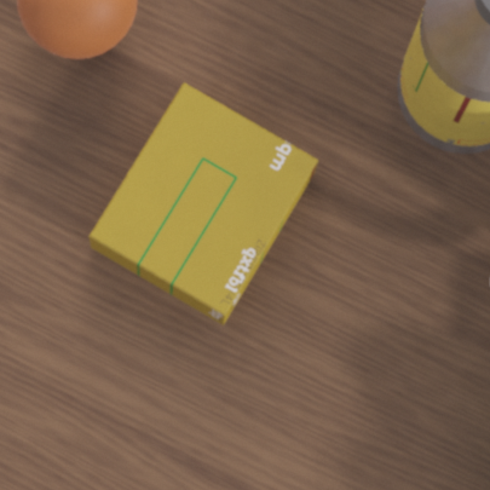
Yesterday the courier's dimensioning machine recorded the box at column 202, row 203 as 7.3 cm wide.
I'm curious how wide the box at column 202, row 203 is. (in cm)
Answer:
7.3
